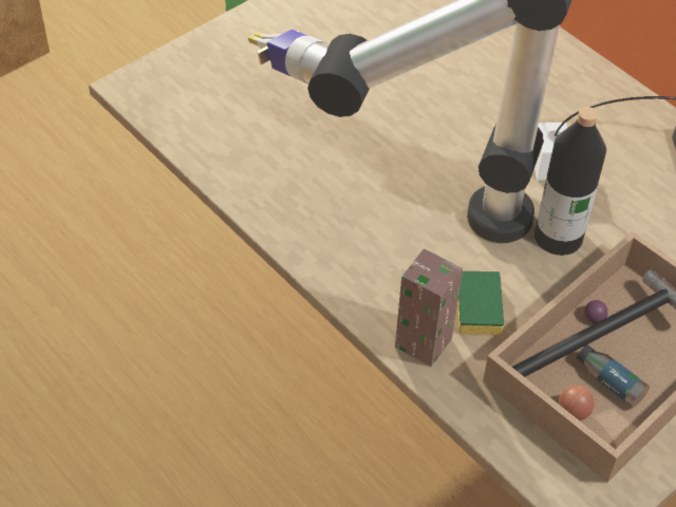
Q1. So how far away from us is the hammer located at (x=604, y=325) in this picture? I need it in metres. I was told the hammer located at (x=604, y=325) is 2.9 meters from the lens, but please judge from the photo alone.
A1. 2.11 meters

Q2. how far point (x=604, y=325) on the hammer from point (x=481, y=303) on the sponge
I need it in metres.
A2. 0.21 meters

